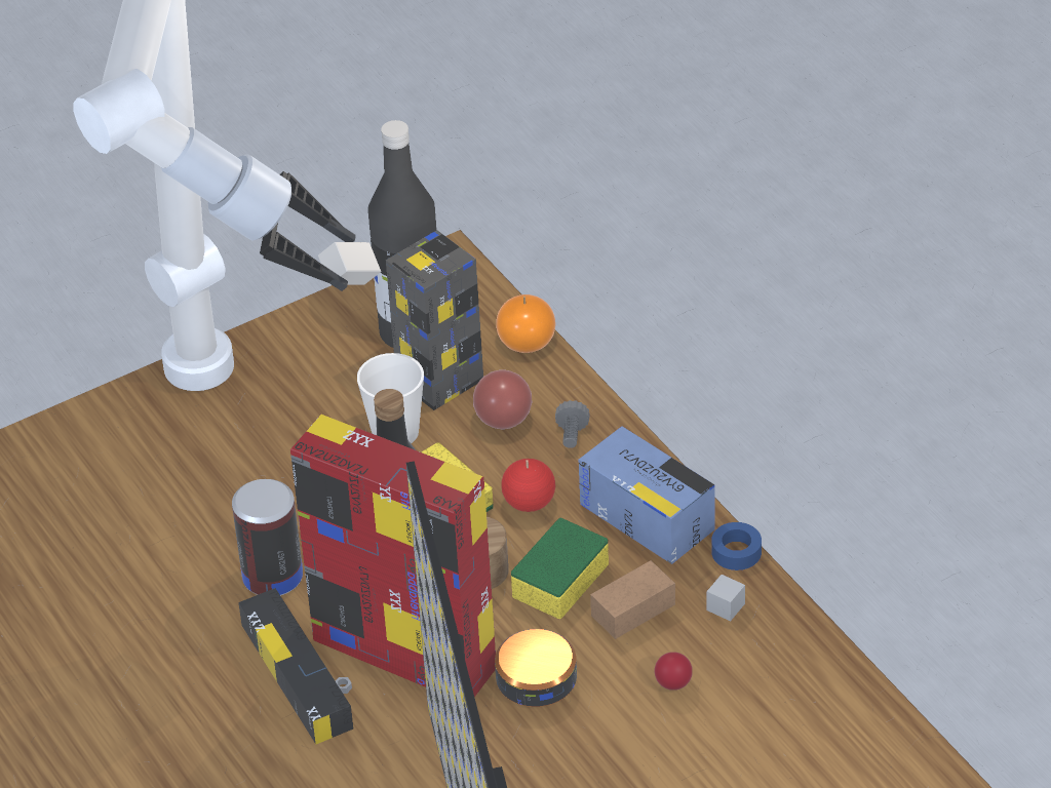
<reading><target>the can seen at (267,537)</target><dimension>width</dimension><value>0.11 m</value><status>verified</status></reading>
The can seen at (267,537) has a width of 0.11 m.
